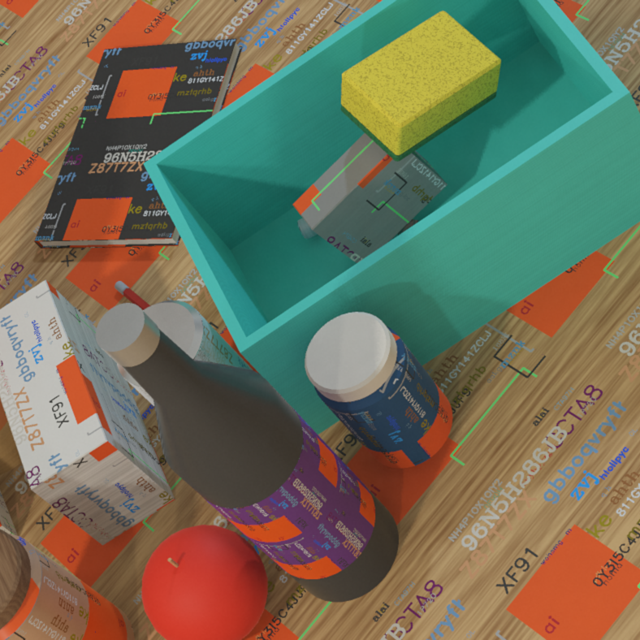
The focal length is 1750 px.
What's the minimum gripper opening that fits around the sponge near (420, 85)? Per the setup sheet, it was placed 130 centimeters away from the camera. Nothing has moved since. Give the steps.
Depth = 130.0 cm, as given
Endpoints: (392, 42), (449, 128)
Apparent size = sqrt((449 - 392)^2 + (128 - 42)^2) = 103 px
Actual size = depth * apparent size / focal length = 130.0 * 103 / 1750 = 7.7 cm
